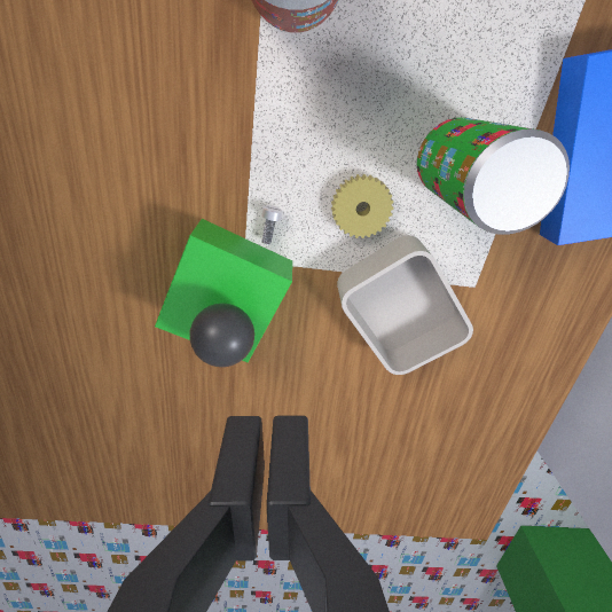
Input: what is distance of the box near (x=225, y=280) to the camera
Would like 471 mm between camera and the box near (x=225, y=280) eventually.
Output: The range from the camera to the box near (x=225, y=280) is 356 mm.
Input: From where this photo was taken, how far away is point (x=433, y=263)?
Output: Point (x=433, y=263) is at a depth of 361 mm.
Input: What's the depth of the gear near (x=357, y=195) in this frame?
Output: Measured from the camera, the gear near (x=357, y=195) is 359 mm away.
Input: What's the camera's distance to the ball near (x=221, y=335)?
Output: The camera sees the ball near (x=221, y=335) at a depth of 322 mm.
